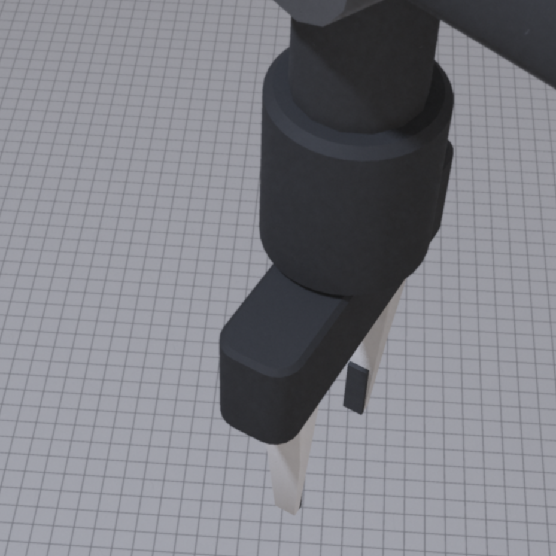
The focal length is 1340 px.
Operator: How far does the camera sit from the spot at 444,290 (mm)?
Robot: 1890
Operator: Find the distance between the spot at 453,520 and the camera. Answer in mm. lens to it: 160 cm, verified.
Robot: 1600
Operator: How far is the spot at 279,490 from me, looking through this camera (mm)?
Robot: 521
